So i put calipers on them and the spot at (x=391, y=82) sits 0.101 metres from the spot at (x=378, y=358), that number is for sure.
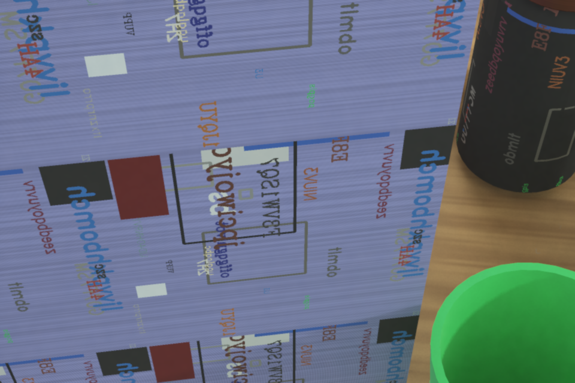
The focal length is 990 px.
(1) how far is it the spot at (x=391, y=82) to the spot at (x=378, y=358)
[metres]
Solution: 0.101 metres
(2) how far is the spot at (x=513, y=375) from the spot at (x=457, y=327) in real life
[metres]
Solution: 0.037 metres
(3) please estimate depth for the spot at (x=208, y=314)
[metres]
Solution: 0.228 metres
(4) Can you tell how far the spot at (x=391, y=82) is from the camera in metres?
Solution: 0.176 metres
